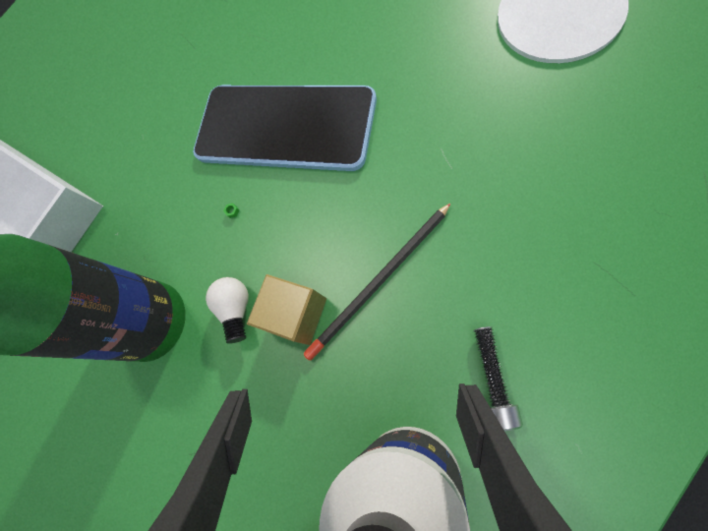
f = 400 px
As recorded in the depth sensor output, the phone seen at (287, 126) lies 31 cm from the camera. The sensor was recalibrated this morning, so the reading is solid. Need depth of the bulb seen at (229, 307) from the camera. 26.5 cm
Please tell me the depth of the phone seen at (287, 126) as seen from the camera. 31 cm
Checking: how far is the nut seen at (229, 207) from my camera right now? 30.9 cm
